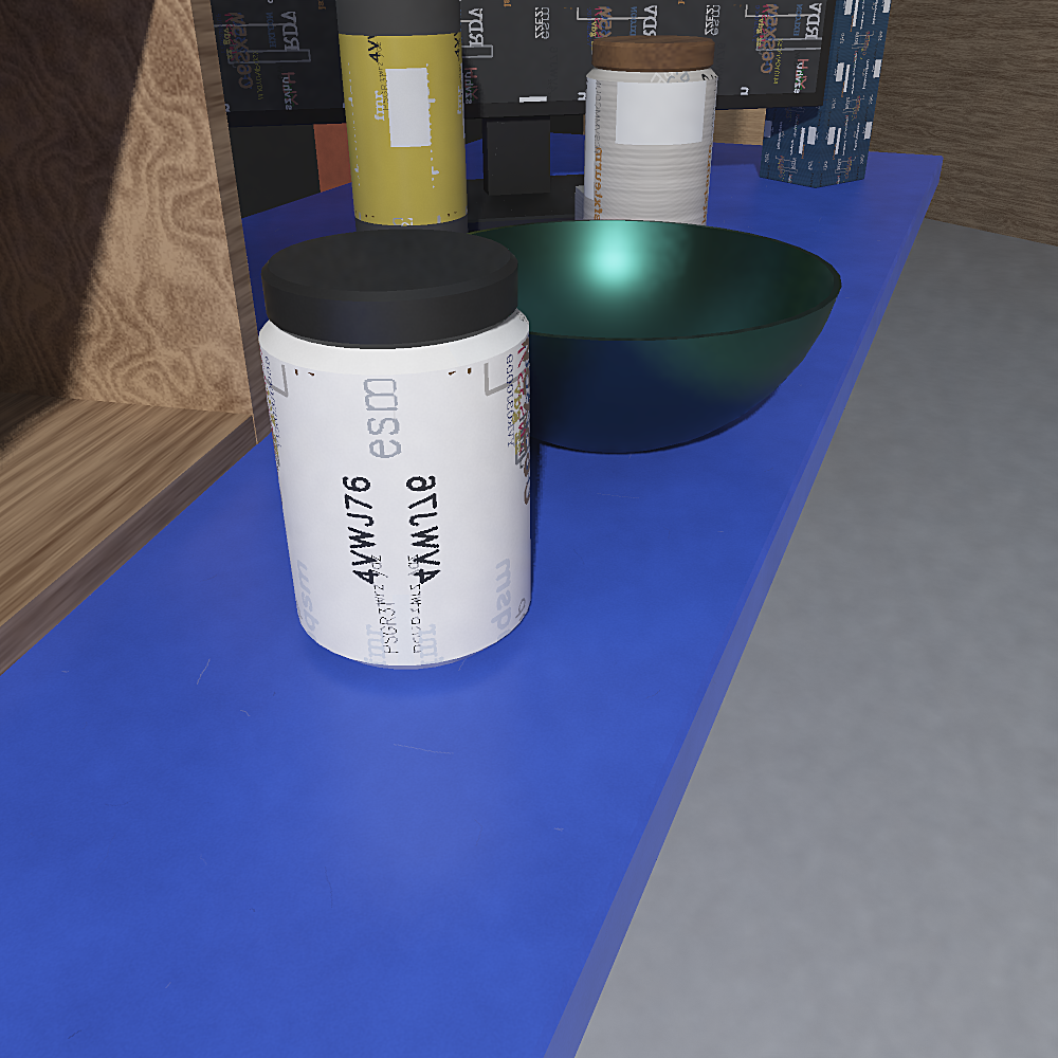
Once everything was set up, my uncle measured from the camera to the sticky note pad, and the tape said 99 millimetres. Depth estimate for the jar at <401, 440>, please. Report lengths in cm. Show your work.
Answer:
Real size ≈ 7.3 cm
Edges: (274, 450), (529, 447)
Size in pixels = √((529 - 274)² + (450 - 447)²) = 255 px
Focal length ≈ 1010 px
Distance = focal length · real size / size in pixels = 1010 · 7.3 / 255 = 28.9 cm
